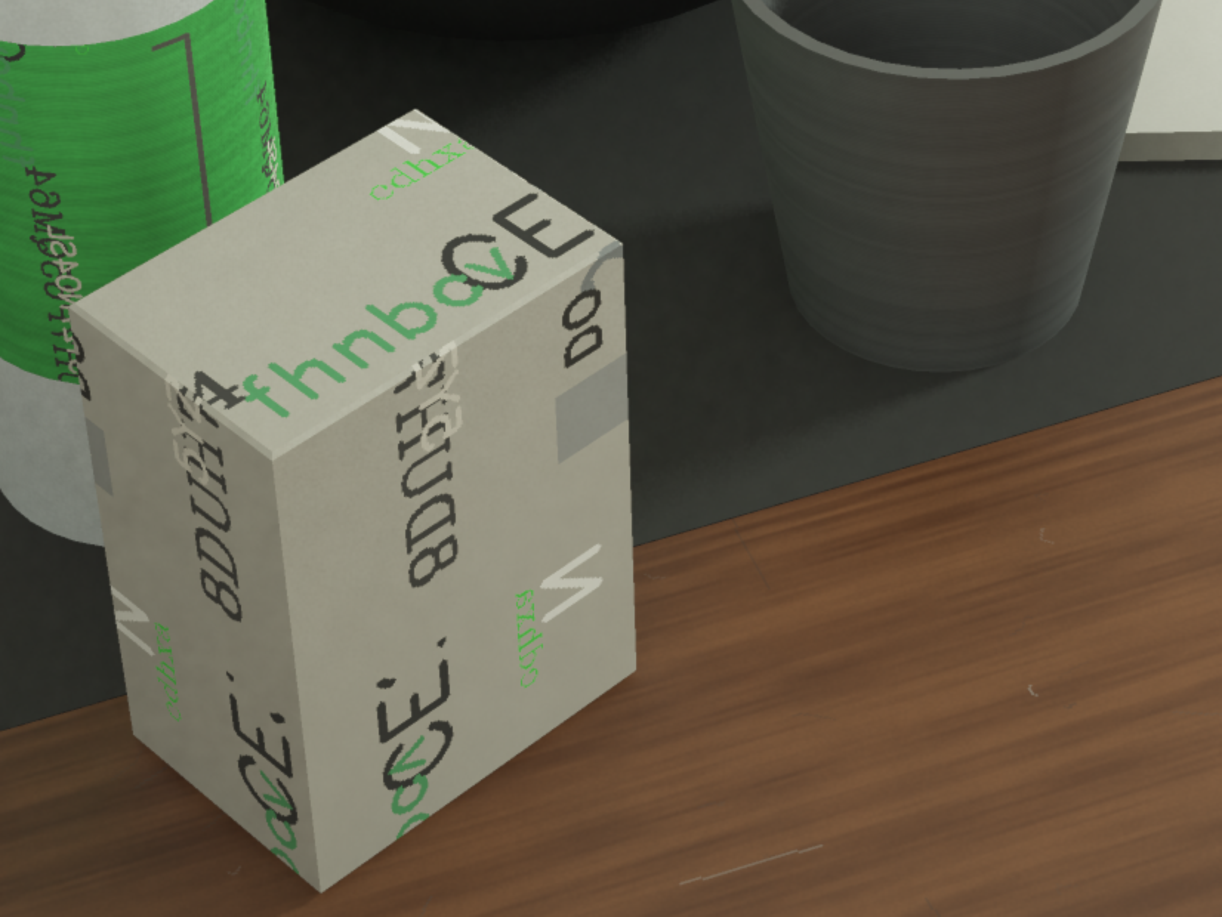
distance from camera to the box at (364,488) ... 0.584 metres.
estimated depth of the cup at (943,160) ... 0.684 metres.
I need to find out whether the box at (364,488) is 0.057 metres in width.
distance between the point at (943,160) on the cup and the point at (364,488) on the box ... 0.148 metres.
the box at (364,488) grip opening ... 0.101 metres.
